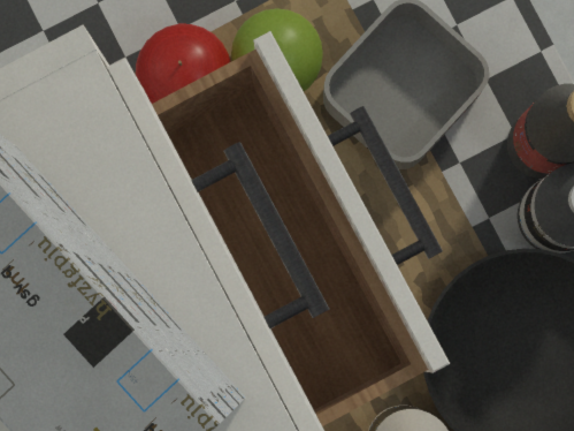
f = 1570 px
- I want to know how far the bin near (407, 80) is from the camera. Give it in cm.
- 137.3 centimeters
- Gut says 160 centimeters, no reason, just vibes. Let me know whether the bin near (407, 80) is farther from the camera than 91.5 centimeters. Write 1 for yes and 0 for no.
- 1
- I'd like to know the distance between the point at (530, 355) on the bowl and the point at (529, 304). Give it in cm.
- 4.3 centimeters
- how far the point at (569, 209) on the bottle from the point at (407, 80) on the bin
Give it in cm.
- 22 centimeters
